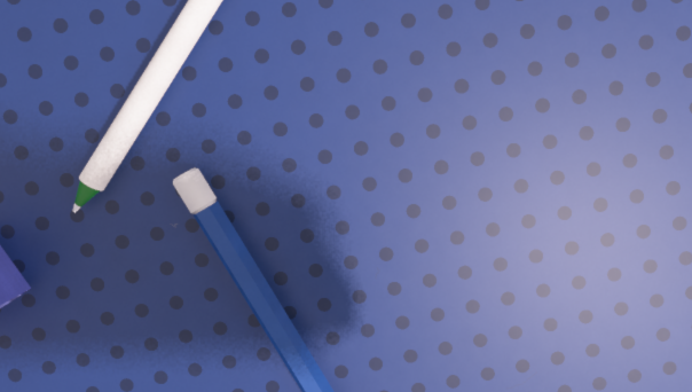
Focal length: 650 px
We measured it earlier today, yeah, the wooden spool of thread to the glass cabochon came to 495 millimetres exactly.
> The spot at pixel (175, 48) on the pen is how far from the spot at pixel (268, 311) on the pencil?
95 millimetres.
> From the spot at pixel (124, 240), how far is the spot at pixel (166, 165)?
31 millimetres.
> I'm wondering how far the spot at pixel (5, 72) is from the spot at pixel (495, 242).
183 millimetres.
